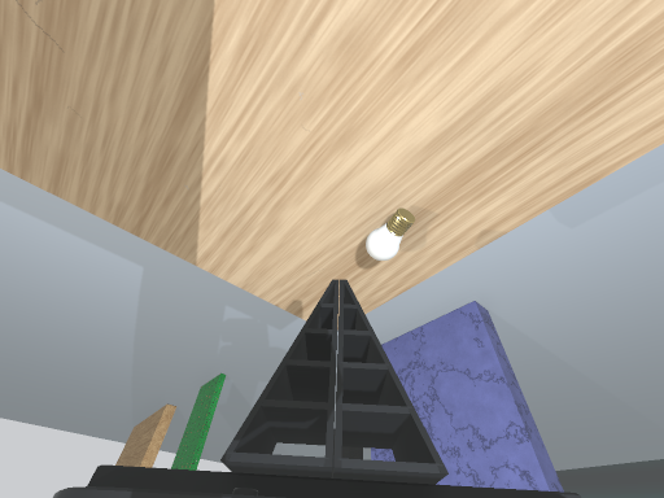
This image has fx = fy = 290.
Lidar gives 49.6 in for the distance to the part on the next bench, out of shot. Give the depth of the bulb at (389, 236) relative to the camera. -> around 6.4 in
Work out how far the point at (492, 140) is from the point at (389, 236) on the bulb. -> around 2.7 in
